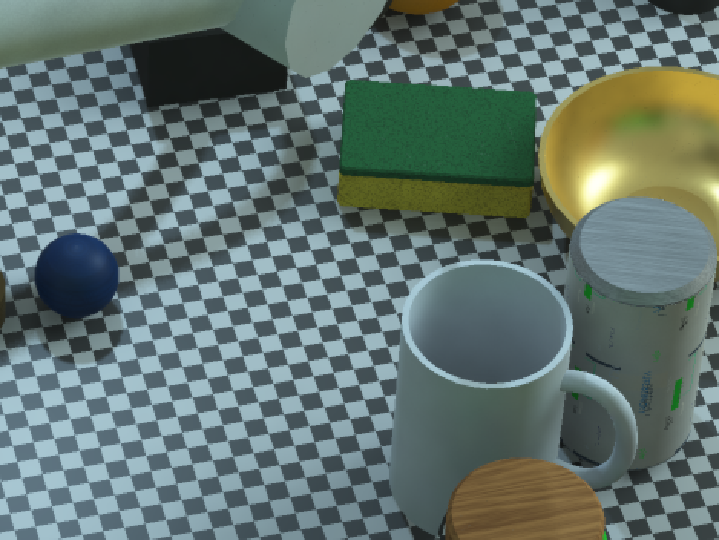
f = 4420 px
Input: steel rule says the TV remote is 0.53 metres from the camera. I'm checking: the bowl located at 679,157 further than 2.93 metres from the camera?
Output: No.
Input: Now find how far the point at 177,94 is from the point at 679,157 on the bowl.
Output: 0.25 metres.
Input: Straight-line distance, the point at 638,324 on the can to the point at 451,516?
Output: 0.15 metres.
